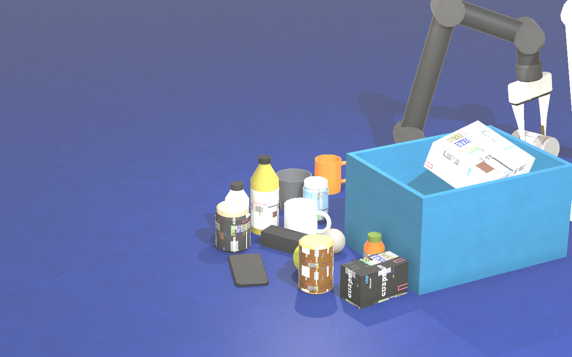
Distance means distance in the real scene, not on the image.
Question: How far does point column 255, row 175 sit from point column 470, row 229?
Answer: 0.53 m

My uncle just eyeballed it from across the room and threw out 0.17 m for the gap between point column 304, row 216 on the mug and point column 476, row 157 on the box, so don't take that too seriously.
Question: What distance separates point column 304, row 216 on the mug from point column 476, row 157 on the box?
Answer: 0.42 m

